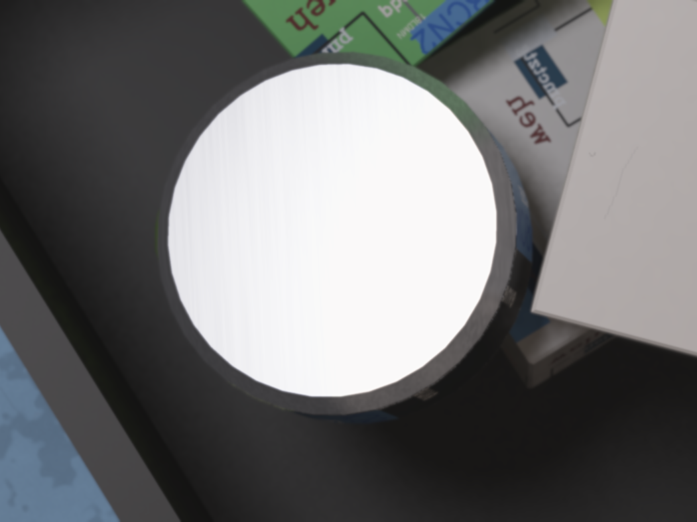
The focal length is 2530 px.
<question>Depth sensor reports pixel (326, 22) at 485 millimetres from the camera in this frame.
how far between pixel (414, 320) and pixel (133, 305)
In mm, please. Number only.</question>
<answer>139</answer>
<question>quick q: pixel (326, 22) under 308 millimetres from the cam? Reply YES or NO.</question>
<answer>NO.</answer>
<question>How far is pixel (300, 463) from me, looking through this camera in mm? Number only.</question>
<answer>573</answer>
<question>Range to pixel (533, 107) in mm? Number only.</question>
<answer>504</answer>
